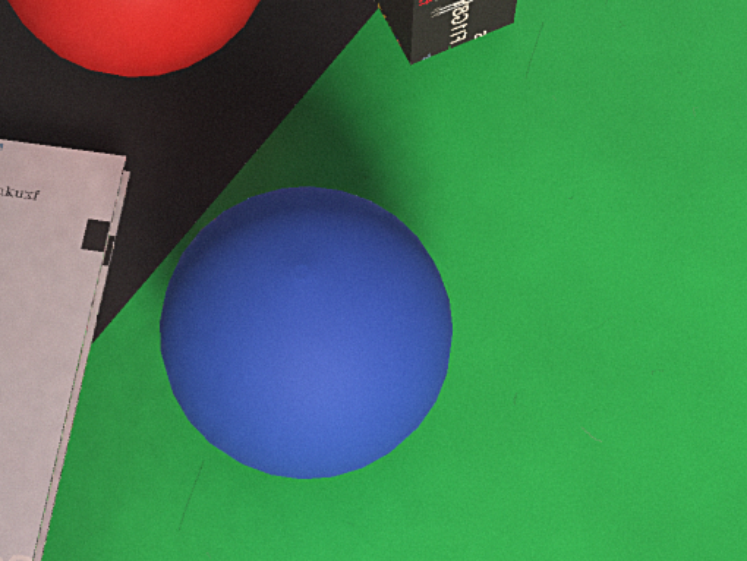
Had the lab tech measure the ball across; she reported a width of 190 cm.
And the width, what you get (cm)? That 190 cm doesn't fit this picture. I'd estimate 6.5 cm.
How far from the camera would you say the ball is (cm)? I'd say 34.9 cm.
